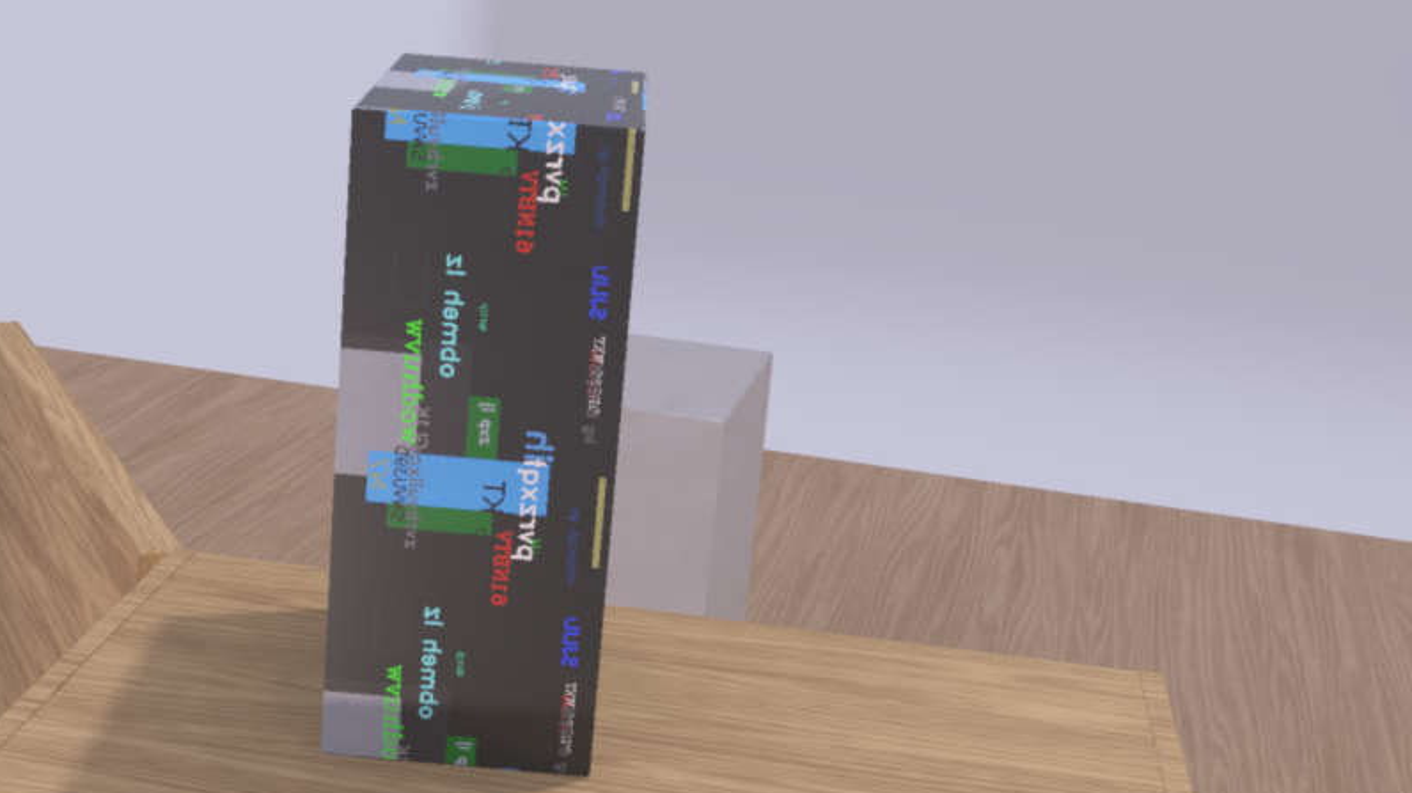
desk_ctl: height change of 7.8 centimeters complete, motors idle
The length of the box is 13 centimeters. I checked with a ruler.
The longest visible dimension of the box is 13 centimeters.
